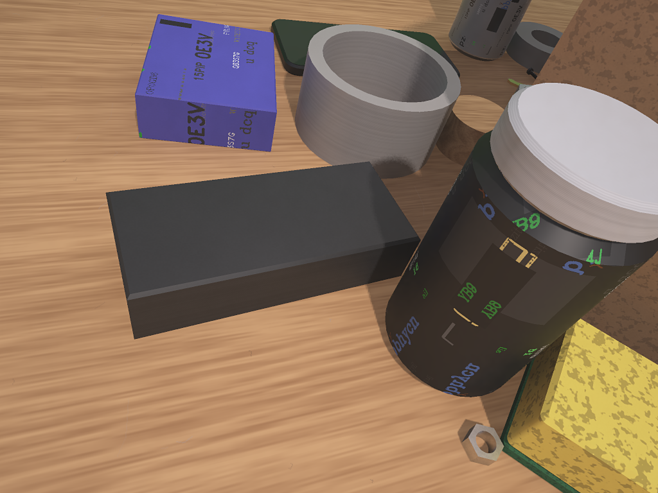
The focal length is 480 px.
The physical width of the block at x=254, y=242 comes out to 6.1 centimetres.
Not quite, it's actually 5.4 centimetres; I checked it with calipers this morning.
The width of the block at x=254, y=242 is 5.4 centimetres.
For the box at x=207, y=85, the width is 6.4 centimetres.
